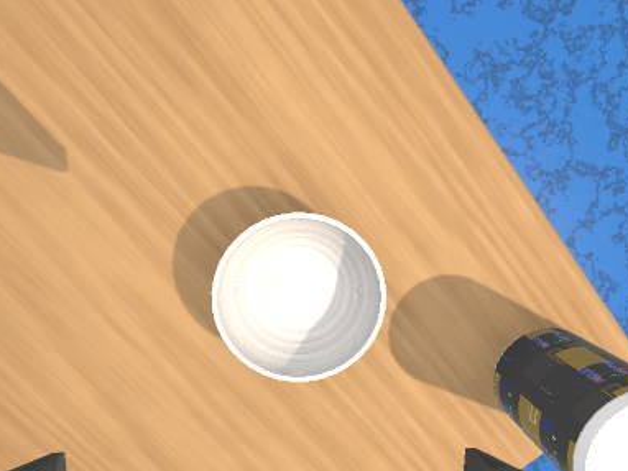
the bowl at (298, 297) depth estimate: 32 centimetres
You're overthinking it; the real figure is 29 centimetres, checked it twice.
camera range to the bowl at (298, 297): 29 centimetres
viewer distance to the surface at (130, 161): 28 centimetres
